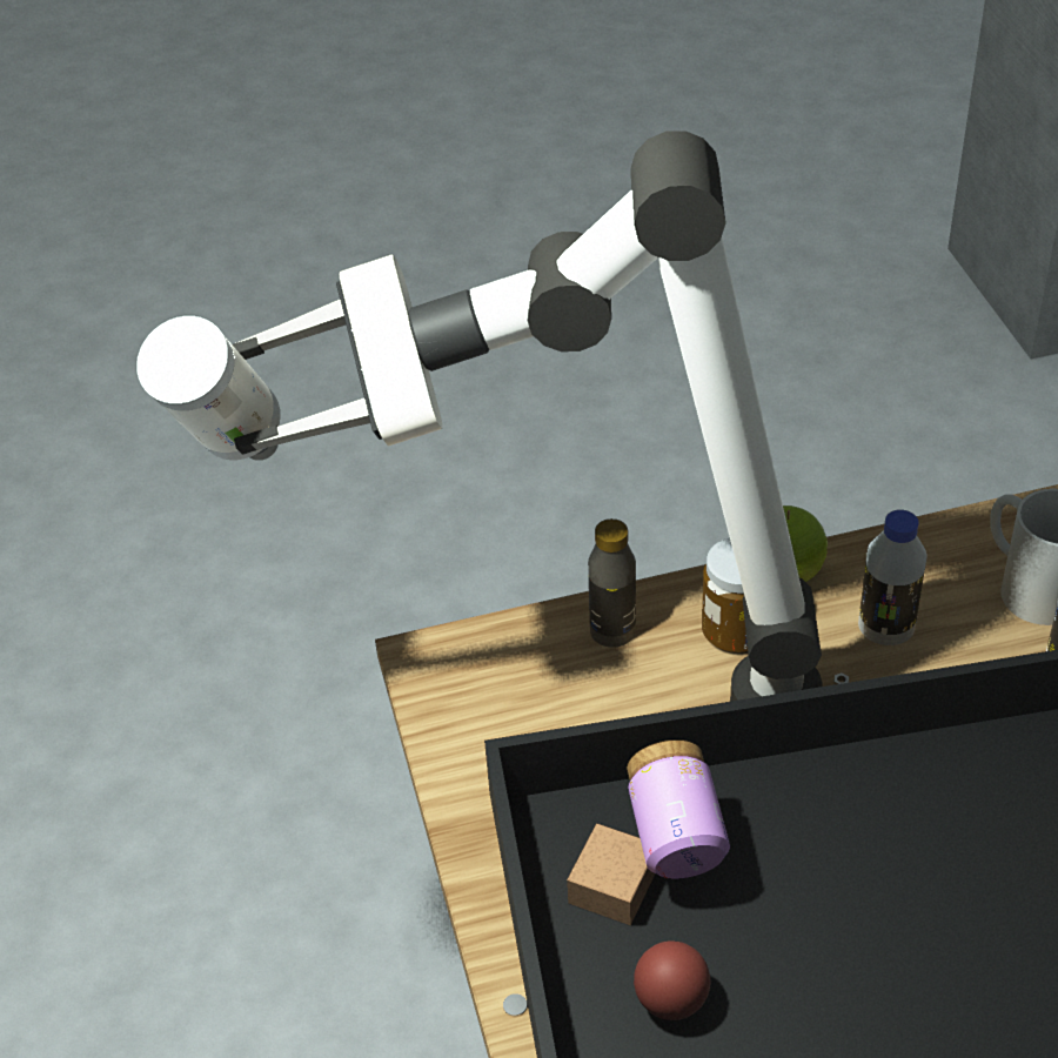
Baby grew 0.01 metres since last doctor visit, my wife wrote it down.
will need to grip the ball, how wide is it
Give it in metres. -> about 0.06 metres
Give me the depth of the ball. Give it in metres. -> about 1.35 metres
